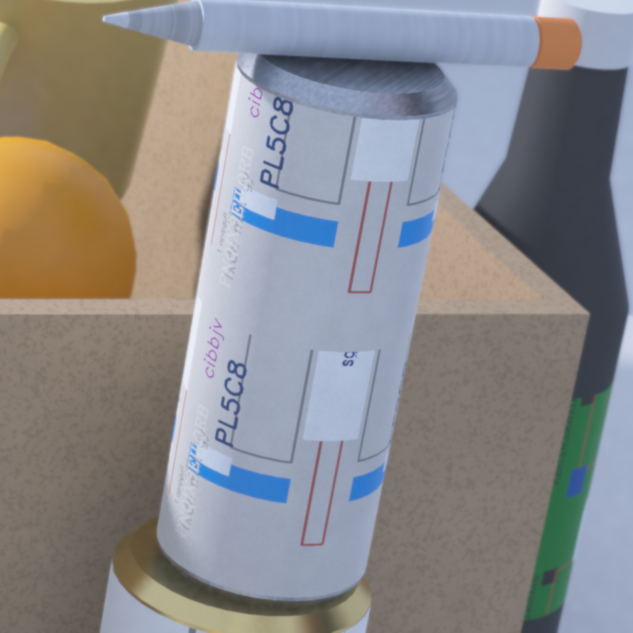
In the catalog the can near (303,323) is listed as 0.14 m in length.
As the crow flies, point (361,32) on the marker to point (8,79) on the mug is 0.258 m.
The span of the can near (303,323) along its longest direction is 0.14 m.
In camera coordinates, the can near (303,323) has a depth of 0.79 m.
